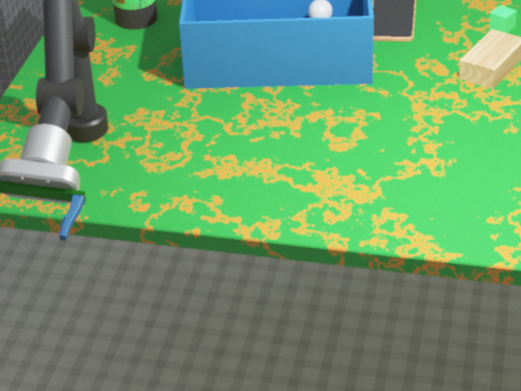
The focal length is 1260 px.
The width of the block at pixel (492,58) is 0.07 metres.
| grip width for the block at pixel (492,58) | 0.07 metres |
